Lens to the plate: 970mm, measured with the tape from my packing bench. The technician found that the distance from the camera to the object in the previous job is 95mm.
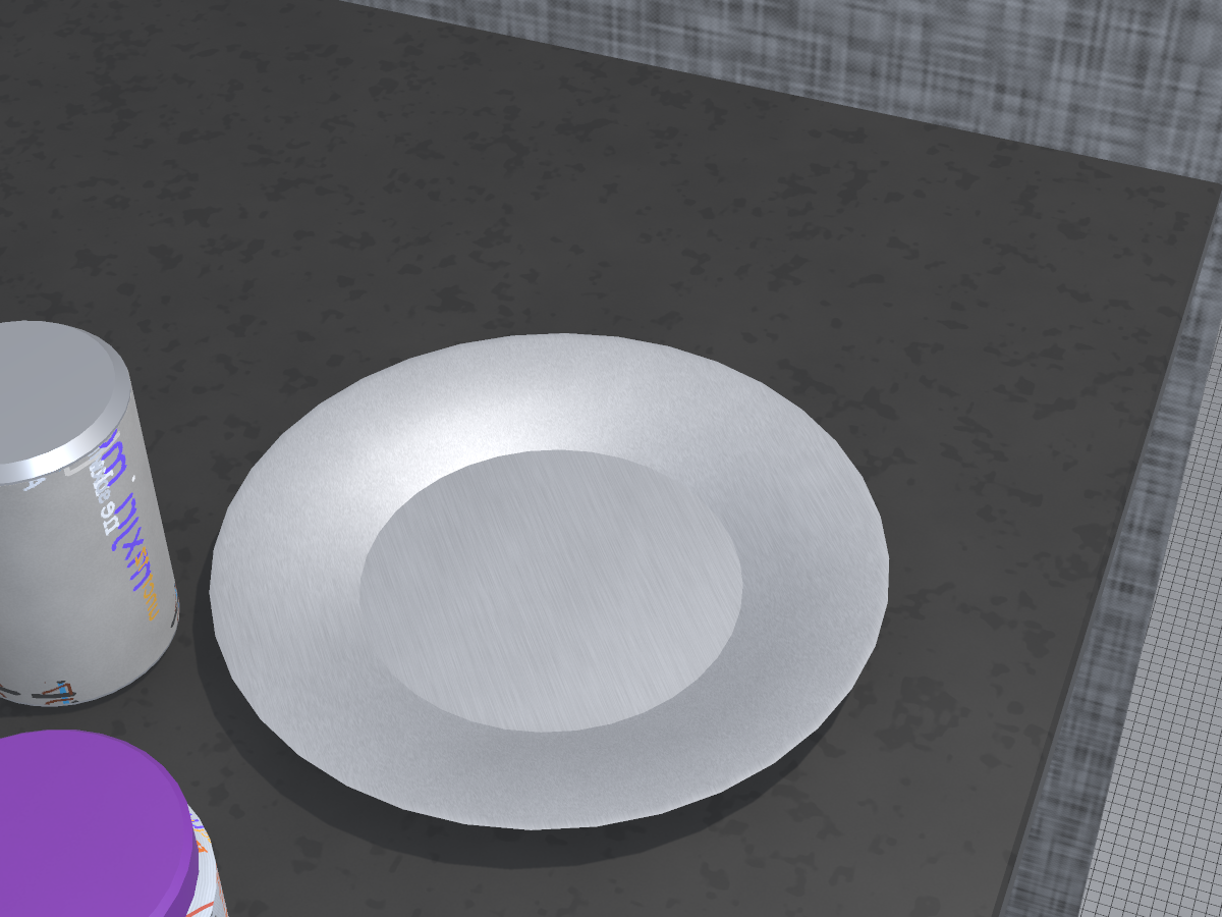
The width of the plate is 295mm.
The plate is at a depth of 970mm.
